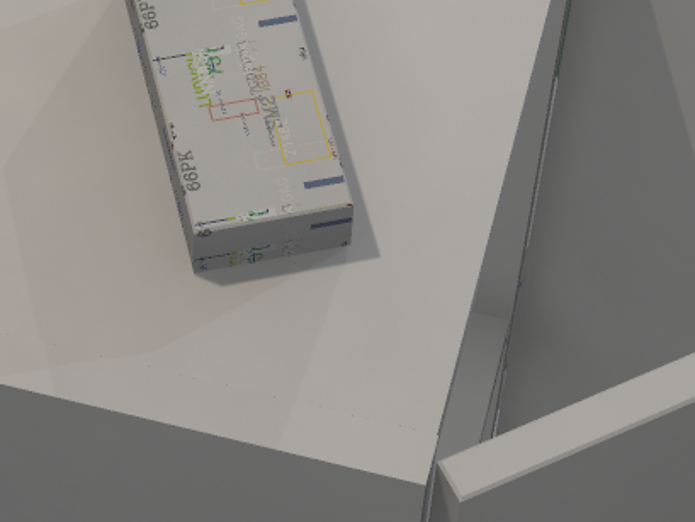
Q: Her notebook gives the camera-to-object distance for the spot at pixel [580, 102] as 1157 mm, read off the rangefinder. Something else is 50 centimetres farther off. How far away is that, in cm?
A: 165.7
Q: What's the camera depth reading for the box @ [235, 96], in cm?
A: 93.1
